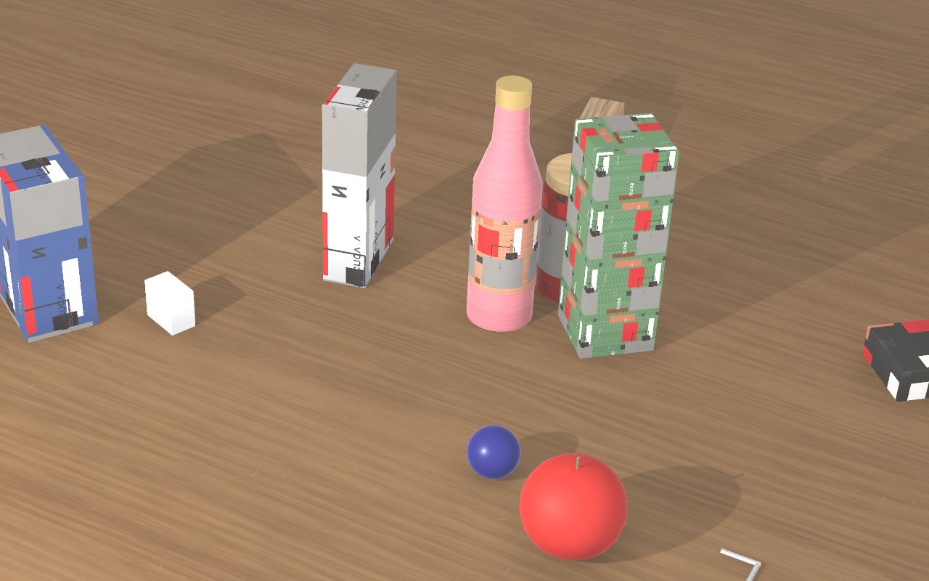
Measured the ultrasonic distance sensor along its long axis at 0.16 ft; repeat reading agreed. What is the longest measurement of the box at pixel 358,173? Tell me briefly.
Approximately 0.7 ft.
